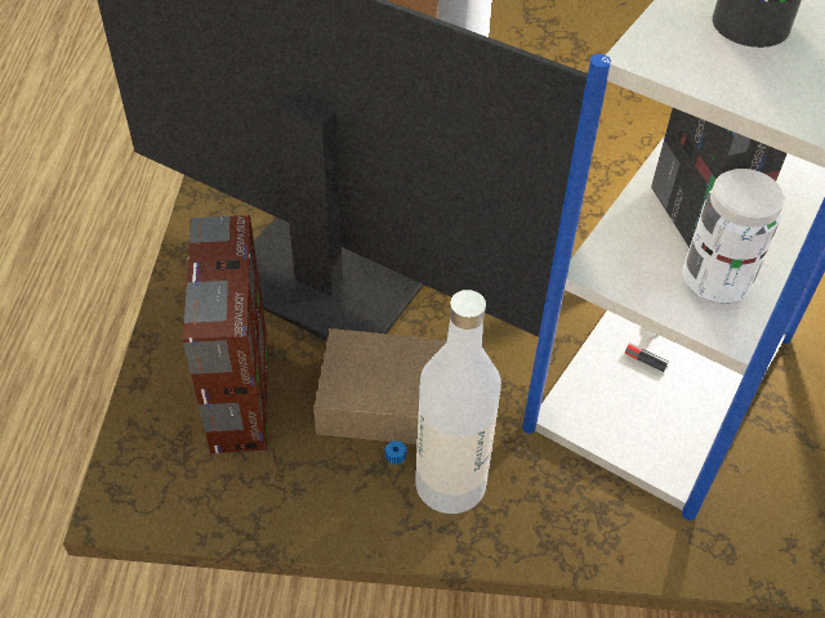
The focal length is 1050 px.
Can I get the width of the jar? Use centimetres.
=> I'd say 6.2cm.
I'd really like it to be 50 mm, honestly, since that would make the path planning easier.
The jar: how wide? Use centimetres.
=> Maybe 6.2cm.
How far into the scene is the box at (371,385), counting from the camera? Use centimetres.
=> I'd say 113.6cm.
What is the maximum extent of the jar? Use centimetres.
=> That's around 12.3cm.
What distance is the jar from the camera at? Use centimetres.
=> Maybe 88cm.
